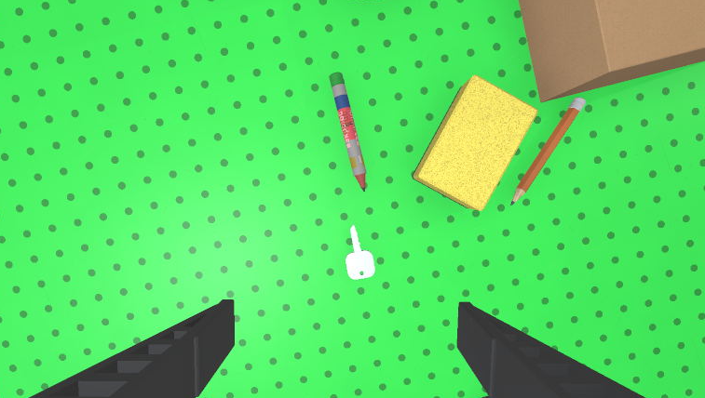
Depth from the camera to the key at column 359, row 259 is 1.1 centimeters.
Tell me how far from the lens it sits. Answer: It looks closer to 30.5 centimeters, so I'd double-check that 1.1 centimeters.
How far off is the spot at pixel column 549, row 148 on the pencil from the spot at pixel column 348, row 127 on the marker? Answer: 18.5 centimeters
